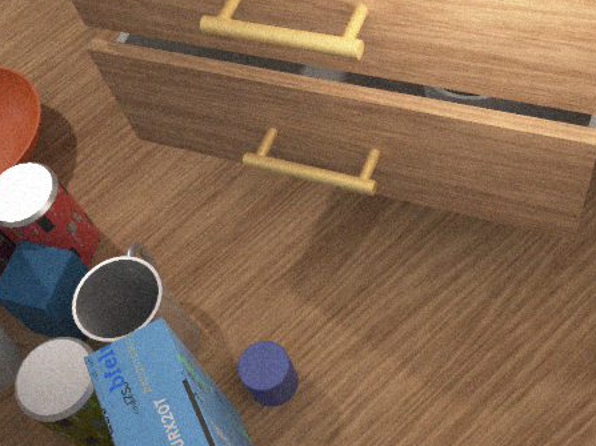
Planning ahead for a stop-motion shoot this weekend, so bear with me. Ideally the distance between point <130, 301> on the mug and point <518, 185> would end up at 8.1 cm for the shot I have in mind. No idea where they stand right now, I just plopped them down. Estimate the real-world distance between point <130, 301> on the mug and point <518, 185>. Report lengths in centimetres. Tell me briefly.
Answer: It comes to 37.5 cm.
